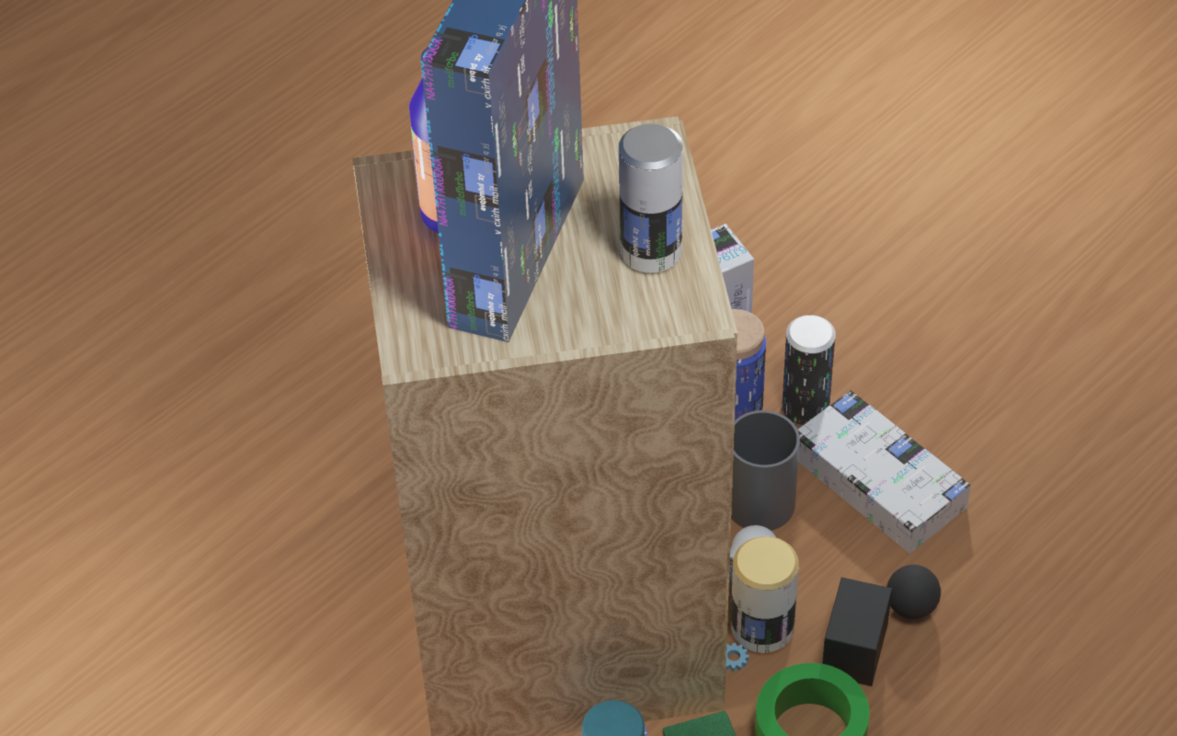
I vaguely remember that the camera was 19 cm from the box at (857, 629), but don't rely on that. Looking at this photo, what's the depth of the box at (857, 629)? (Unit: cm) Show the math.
Actual span: about 9.3 cm
Edge pixels: (845, 672), (868, 583)
Span in pixels = sqrt((868 - 845)^2 + (672 - 583)^2) = 92 px
Focal length: about 2480 px
Distance = focal length * actual span / span in pixels = 2480 * 9.3 / 92 = 250.7 cm
